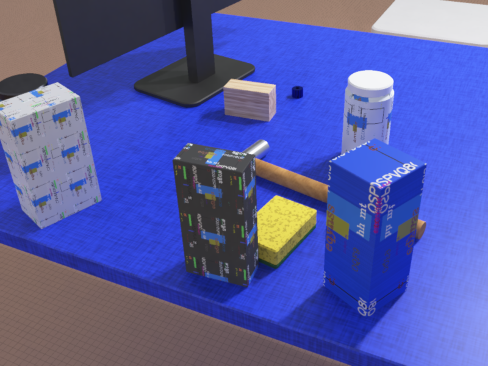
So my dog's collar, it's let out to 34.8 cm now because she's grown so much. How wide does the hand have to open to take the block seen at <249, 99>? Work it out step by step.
Distance ≈ 109.1 cm
Endpoints: (247, 117), (252, 82)
Size in pixels = sqrt((252 - 247)^2 + (117 - 82)^2) = 35 px
Focal length ≈ 600 px
Real size = distance * size in pixels / focal length = 109.1 * 35 / 600 = 6.4 cm
